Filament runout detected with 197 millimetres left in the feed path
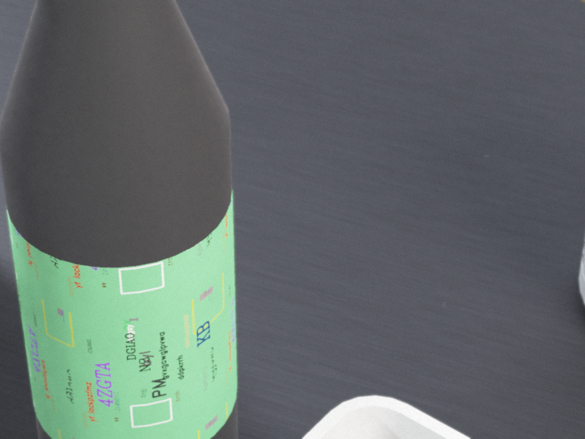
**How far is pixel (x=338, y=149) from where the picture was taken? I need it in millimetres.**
649 millimetres

